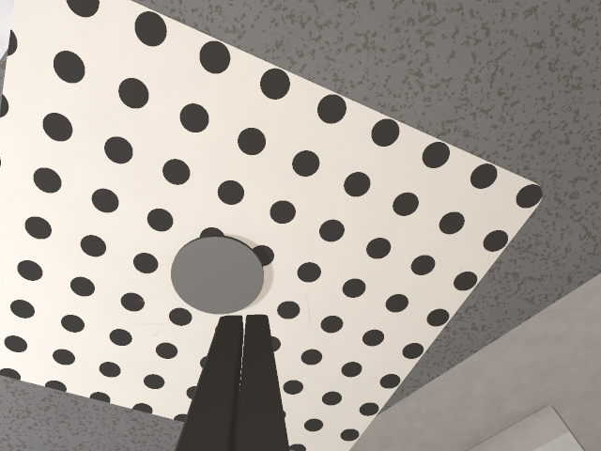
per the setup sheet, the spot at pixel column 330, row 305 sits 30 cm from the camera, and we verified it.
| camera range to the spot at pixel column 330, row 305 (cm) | 30 |
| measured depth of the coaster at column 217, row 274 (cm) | 28 |
